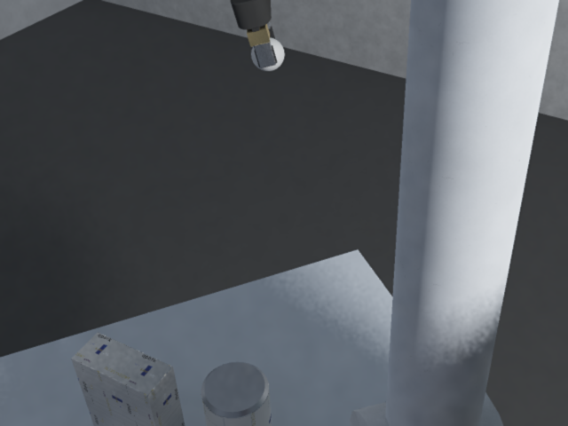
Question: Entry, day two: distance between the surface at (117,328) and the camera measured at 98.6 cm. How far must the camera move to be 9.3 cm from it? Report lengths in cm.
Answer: 89.3 cm

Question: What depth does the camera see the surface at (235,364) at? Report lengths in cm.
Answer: 79.1 cm

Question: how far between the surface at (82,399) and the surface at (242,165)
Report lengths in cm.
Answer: 191 cm

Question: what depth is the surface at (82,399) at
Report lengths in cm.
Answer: 89.4 cm

